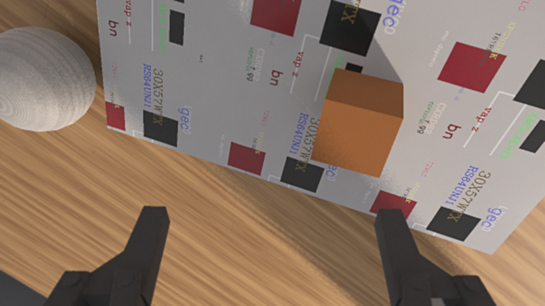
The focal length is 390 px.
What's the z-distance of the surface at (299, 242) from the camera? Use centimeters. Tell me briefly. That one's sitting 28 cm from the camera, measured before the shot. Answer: I'll go with the given 28 cm.
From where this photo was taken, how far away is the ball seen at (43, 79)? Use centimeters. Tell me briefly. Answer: The camera is 19.3 cm from the ball seen at (43, 79).
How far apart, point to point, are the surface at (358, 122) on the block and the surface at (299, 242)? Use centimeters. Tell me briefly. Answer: Straight line: 14.7 cm.
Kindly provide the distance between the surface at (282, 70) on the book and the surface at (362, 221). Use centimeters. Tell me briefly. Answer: It comes to 12 cm.
